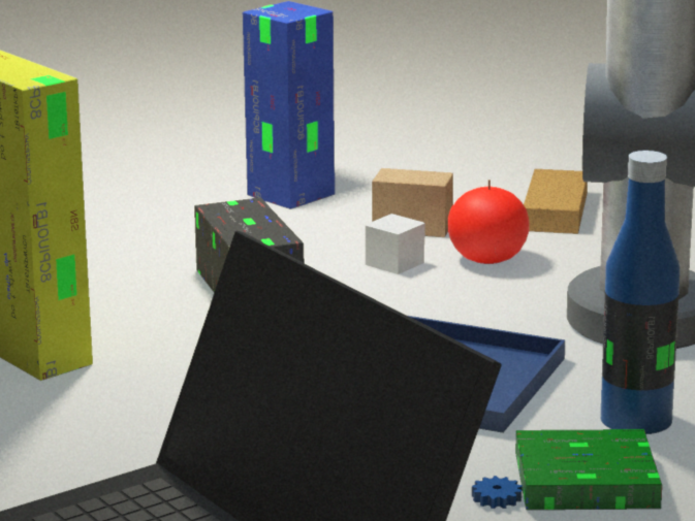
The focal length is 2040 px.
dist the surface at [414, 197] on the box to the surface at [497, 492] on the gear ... 60 centimetres.
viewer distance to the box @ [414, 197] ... 212 centimetres.
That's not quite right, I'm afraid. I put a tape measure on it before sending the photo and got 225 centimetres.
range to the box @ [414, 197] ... 225 centimetres.
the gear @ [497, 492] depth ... 167 centimetres.
